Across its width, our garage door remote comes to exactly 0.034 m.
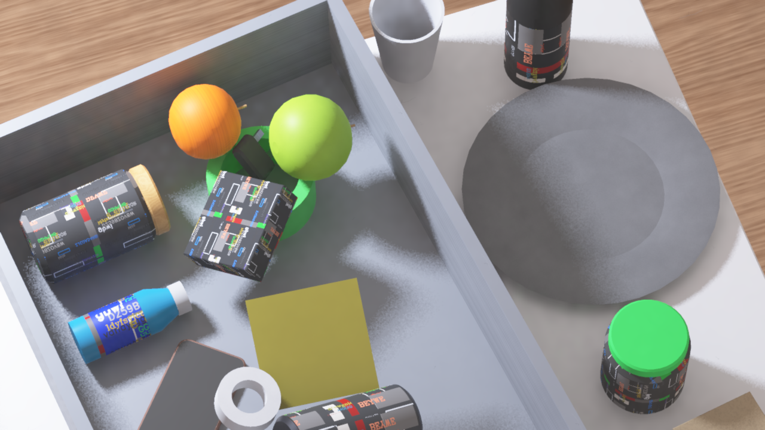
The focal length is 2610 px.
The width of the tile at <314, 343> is 0.1 m.
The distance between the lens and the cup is 2.61 m.
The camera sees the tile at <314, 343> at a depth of 2.35 m.
